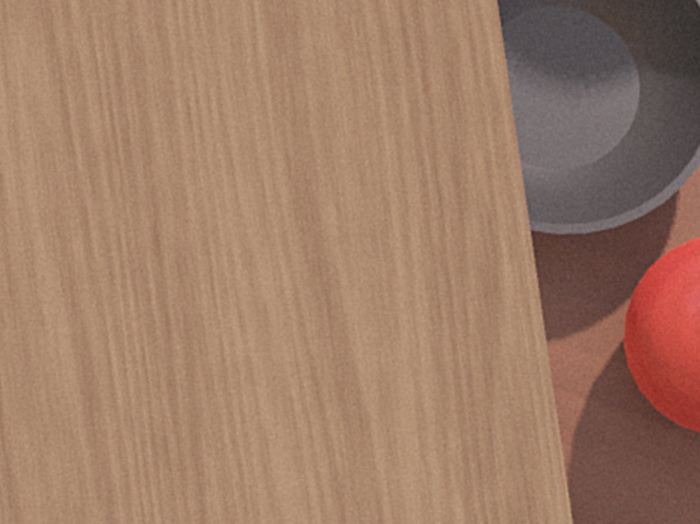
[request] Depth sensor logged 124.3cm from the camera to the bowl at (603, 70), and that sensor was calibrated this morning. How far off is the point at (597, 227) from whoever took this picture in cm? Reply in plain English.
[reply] The depth is 121.1cm.
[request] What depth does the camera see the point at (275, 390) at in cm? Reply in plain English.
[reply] That's 73cm.
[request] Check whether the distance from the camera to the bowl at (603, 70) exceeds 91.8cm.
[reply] Yes
